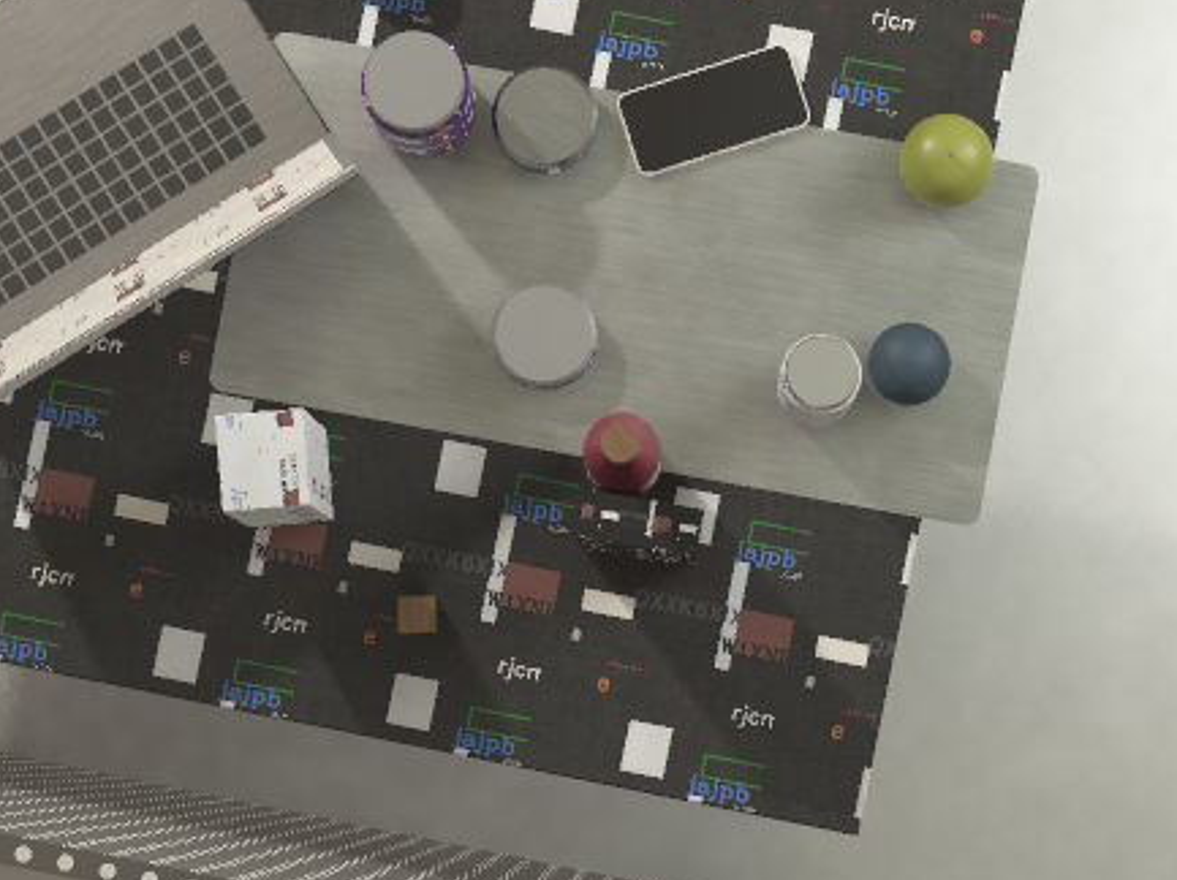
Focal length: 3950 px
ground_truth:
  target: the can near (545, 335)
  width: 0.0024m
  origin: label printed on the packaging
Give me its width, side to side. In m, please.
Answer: About 0.08m, going by the photo. Is 0.0024m a typo?
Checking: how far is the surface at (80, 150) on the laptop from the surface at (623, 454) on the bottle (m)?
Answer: 0.56m
